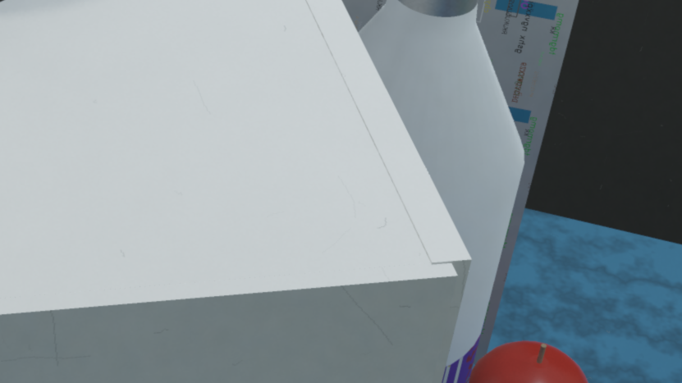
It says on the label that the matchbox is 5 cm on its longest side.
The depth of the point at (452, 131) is 65 cm.
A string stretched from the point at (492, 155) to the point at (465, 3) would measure 6 cm.
